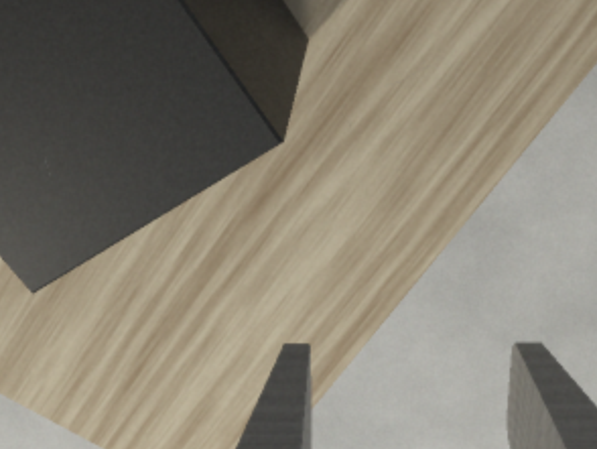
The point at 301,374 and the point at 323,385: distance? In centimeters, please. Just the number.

22.2

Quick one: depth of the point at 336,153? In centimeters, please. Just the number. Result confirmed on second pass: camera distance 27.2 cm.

27.2

